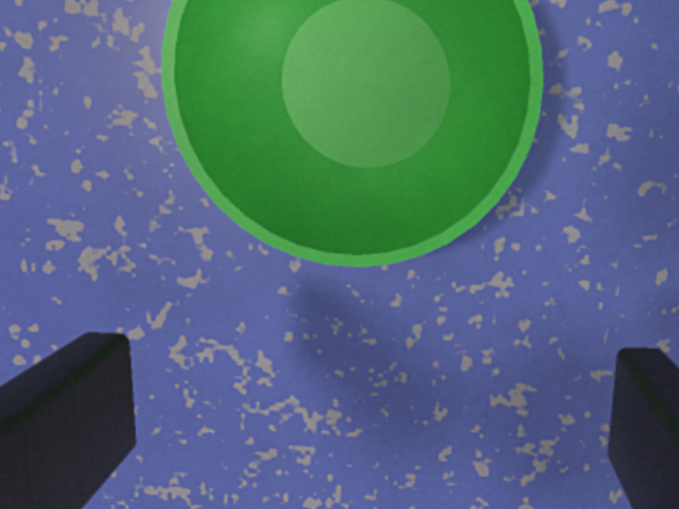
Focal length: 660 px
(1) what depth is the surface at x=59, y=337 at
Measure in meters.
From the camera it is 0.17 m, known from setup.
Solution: 0.17
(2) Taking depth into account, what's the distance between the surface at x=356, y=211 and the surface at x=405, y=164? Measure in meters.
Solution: 0.015
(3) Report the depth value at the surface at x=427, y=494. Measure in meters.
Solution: 0.165
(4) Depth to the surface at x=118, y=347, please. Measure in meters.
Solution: 0.097
